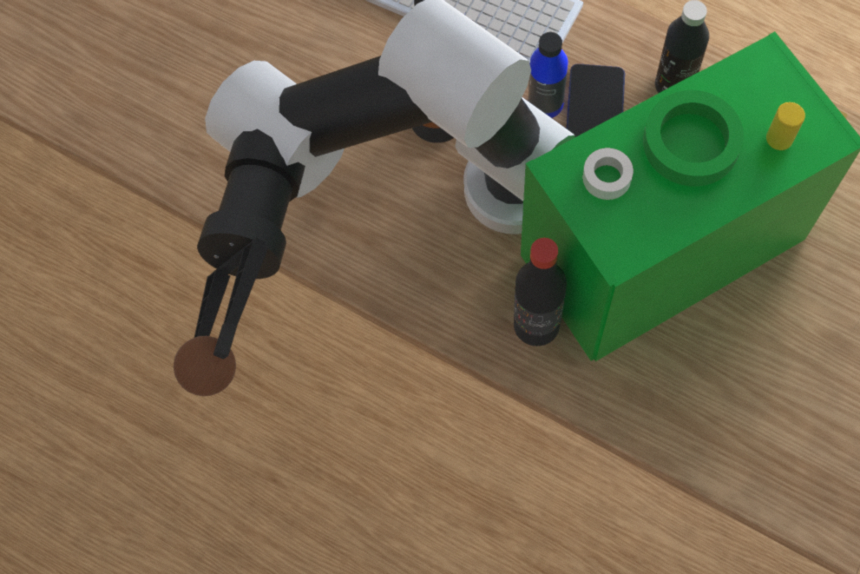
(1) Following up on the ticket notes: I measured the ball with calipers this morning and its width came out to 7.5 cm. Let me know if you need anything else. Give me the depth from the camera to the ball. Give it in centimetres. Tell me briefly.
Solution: It's 139 cm away.
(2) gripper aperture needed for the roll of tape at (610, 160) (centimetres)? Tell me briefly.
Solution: 7.2 cm
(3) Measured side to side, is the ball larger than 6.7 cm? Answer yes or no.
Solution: yes
